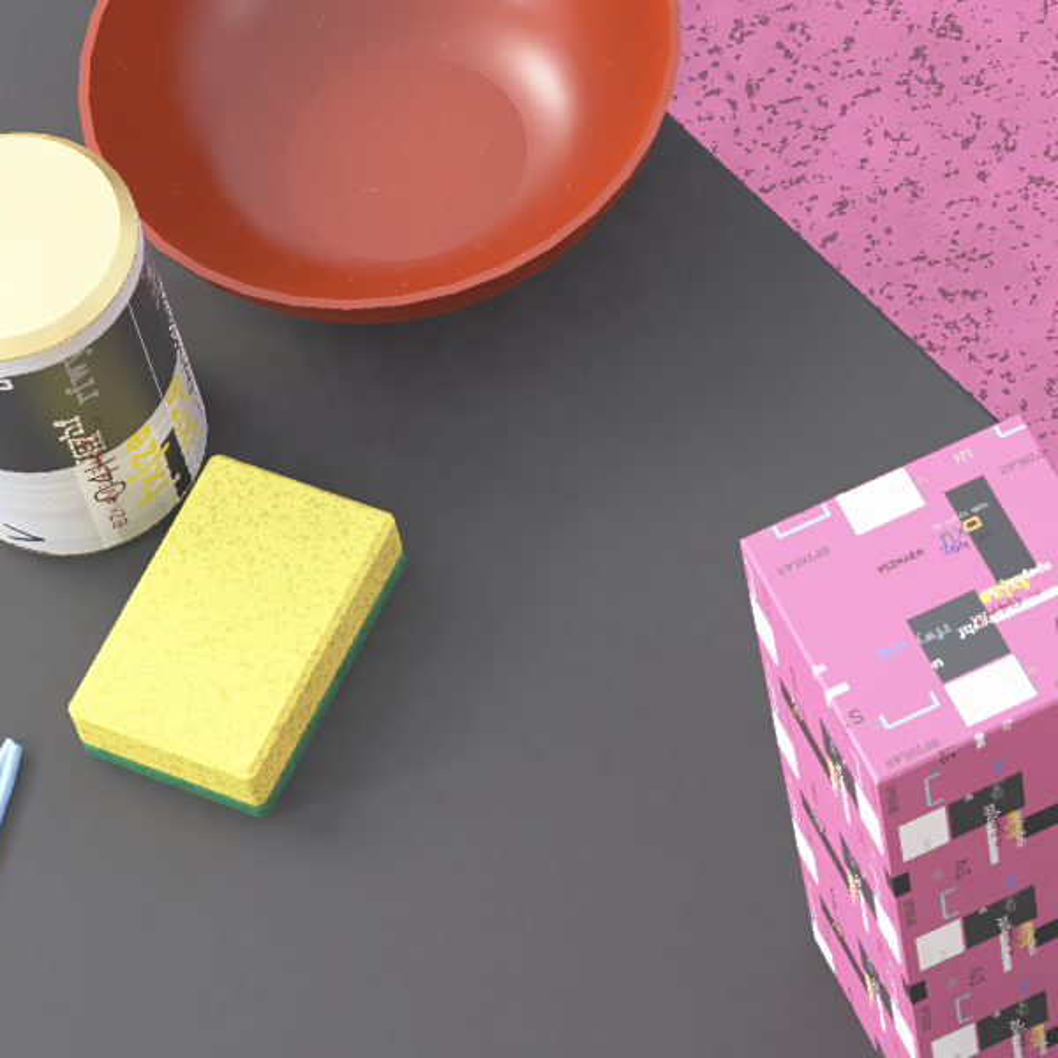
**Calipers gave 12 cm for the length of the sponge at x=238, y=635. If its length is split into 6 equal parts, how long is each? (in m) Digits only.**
0.02

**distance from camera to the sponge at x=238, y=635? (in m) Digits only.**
1.86

